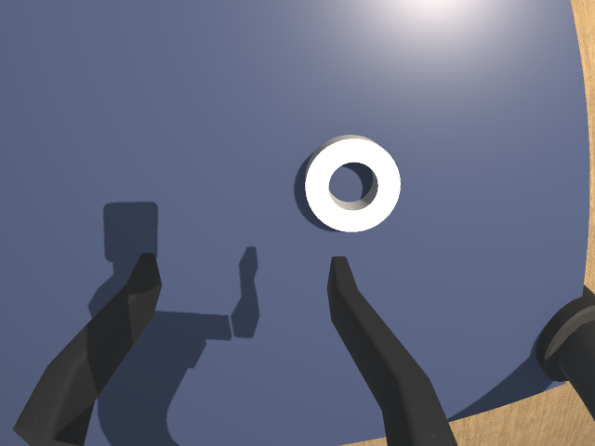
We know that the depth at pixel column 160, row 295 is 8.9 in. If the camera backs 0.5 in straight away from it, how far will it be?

9.4 in

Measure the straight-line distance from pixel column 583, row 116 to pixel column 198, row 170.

8.8 in

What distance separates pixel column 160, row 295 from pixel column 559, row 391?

55.2 in

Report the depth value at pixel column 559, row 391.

42.4 in

